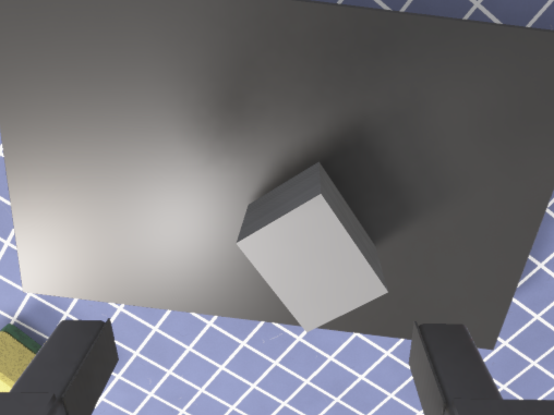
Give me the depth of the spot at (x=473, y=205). 185 millimeters
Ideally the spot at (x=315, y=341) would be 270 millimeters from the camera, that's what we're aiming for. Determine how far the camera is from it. 258 millimeters
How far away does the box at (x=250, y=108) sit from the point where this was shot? 175 millimeters
